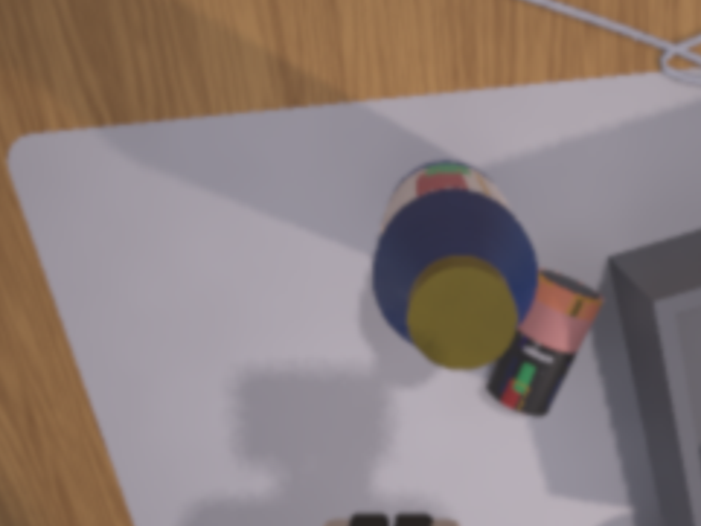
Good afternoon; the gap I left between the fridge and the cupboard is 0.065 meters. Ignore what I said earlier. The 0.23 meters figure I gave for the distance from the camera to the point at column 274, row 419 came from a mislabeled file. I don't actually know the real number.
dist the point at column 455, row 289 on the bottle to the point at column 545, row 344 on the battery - 0.124 meters
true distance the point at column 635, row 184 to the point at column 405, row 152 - 0.104 meters
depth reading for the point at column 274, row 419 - 0.345 meters
